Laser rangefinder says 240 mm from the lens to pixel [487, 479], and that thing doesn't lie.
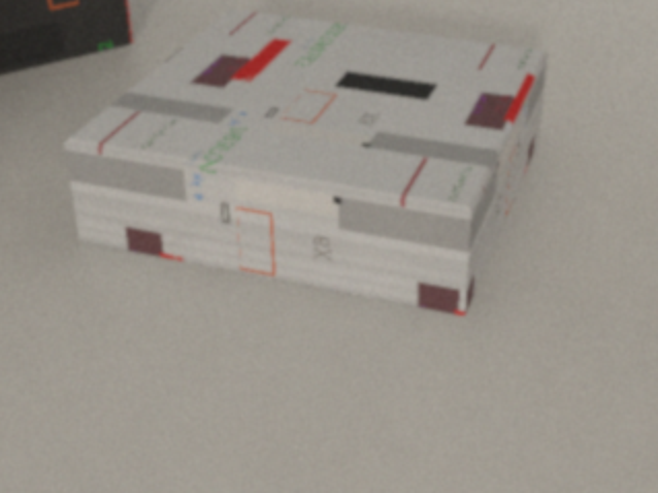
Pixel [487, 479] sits 240 mm from the camera.
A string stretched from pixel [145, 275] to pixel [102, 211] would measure 23 mm.
